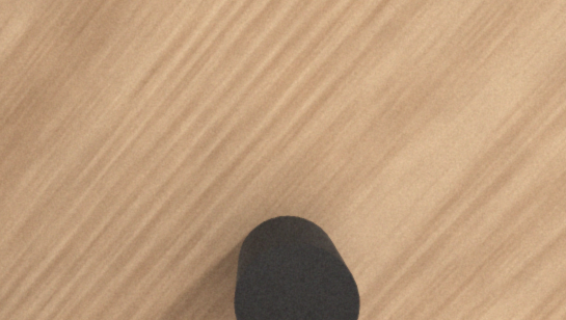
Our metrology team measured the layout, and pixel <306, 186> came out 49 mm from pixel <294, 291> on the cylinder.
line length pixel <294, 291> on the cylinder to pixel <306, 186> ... 49 mm
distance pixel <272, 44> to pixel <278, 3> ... 16 mm
